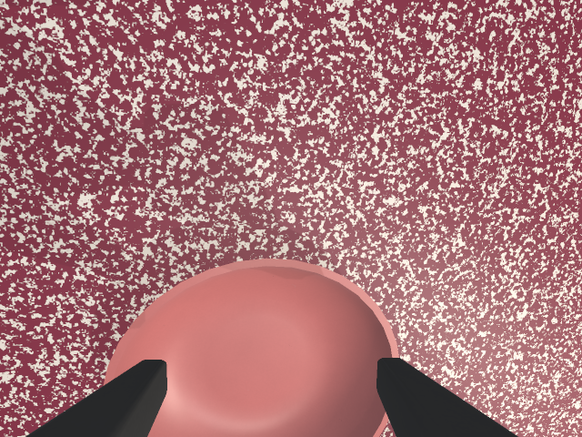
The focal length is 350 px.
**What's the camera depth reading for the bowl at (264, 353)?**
16.4 centimetres

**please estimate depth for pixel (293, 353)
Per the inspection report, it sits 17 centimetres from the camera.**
17 centimetres

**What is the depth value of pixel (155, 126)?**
13.8 centimetres

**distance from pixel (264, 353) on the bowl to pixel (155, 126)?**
11.2 centimetres

